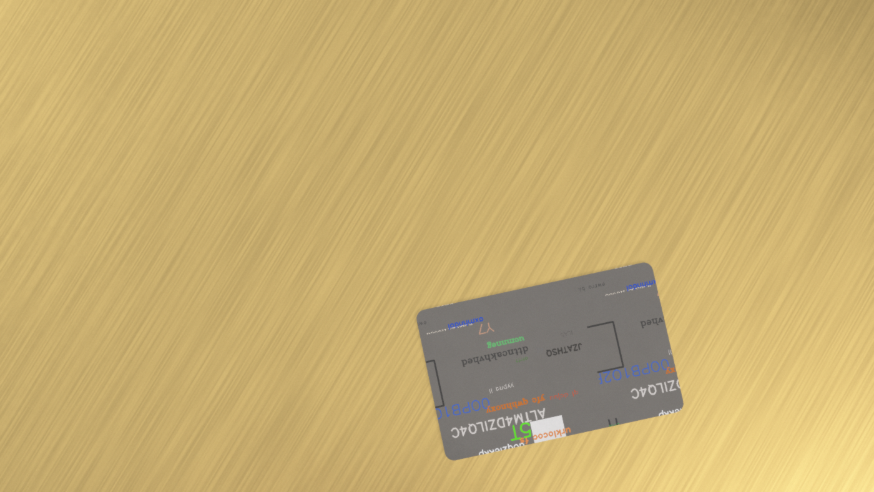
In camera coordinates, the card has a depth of 37.2 cm.
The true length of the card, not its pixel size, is 8.6 cm.
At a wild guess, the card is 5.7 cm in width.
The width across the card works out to 5.4 cm.
